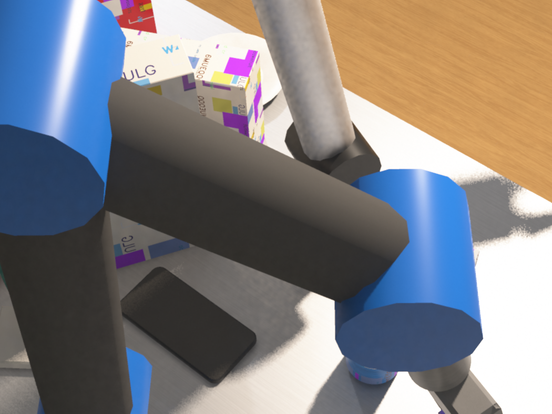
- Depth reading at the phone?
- 113.2 cm
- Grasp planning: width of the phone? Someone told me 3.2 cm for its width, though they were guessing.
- 7.5 cm
